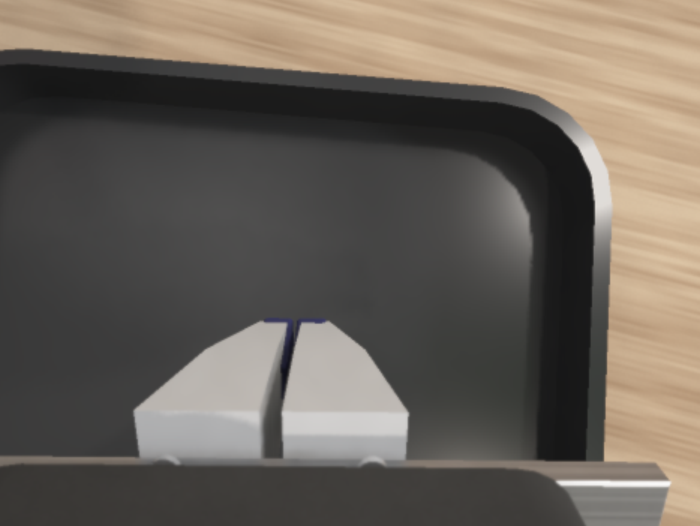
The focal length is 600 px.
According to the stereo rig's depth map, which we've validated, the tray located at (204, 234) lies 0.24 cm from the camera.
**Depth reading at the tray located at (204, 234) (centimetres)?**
It looks closer to 24.7 cm, so I'd double-check that 0.24 cm.

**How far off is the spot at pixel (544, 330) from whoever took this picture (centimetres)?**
About 24.6 cm

